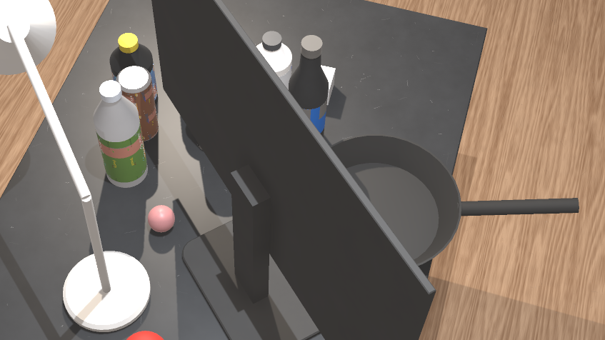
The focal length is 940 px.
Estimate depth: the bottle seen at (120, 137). 135 cm
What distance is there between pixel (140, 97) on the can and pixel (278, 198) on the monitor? 39.8 cm
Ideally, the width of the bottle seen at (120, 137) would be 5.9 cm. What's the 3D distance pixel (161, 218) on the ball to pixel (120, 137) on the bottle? 13.7 cm
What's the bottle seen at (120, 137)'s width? 6.3 cm
